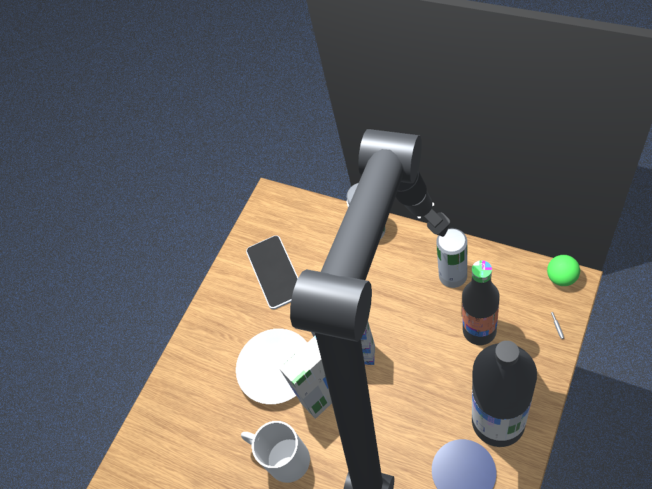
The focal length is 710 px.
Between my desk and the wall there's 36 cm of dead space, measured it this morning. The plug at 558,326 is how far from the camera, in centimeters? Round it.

Approximately 125 cm

